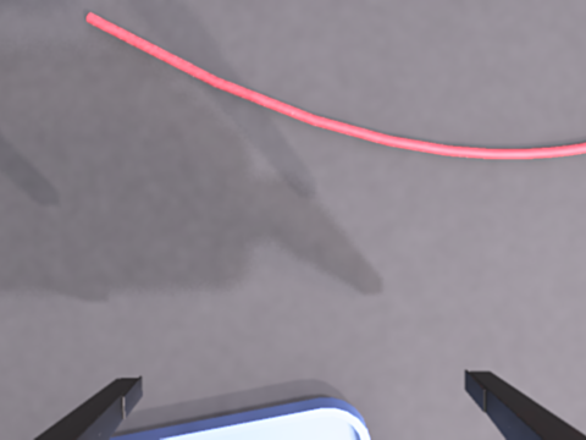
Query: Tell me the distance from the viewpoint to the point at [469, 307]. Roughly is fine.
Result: 0.24 m
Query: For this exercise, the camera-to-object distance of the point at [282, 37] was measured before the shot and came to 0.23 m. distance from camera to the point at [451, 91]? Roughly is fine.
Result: 0.23 m
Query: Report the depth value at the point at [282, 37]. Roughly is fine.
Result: 0.23 m
